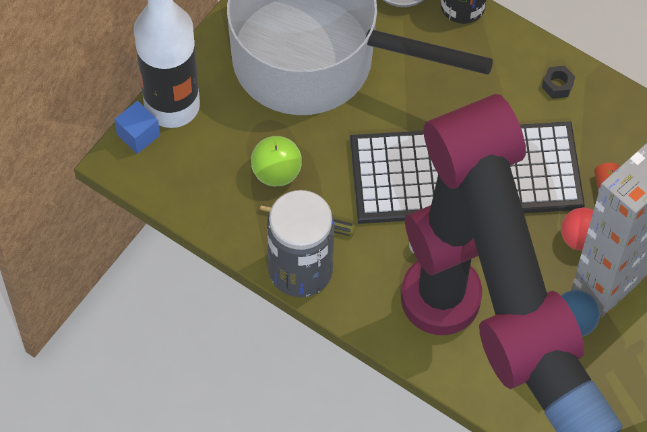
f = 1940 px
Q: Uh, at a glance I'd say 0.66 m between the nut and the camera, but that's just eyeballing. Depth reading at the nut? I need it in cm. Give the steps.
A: Physical size ~ 3.9 cm
Edge pixels: (544, 76), (571, 87)
Size in the image = sqrt((571 - 544)**2 + (87 - 76)**2) = 29 px
Depth = focal length * physical size / size in the image = 1940 * 3.9 / 29 = 260.9 cm
